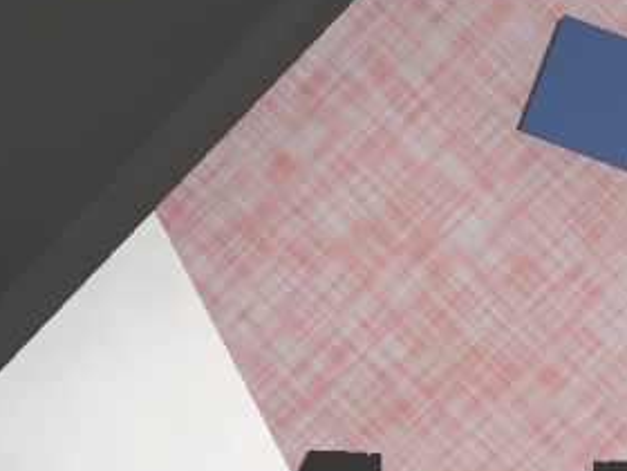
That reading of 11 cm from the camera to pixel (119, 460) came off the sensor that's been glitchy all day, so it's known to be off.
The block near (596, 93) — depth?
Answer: About 26.4 cm from the camera.
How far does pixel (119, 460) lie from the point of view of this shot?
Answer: The camera is 31.4 cm from pixel (119, 460).
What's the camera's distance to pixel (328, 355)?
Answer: I'd estimate 30.3 cm.
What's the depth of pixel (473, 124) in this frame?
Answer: It's roughly 29.2 cm from the lens.
